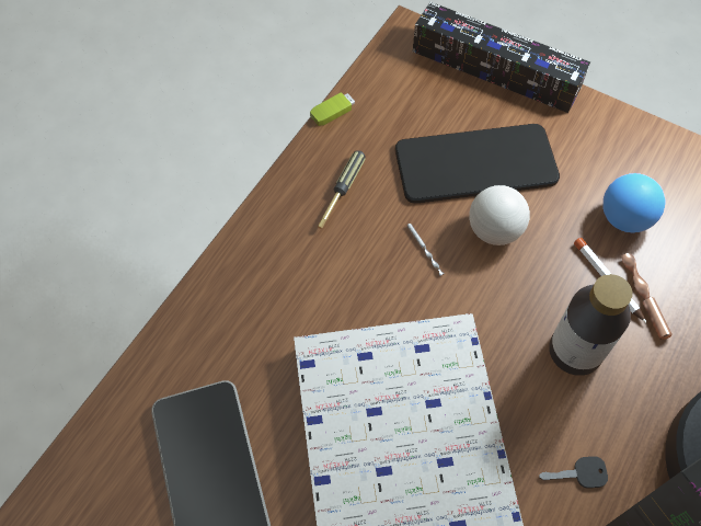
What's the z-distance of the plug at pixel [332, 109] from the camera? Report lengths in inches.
around 34 in
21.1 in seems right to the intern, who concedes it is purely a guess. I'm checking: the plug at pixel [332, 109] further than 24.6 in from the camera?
yes
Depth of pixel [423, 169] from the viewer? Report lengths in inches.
around 32.6 in
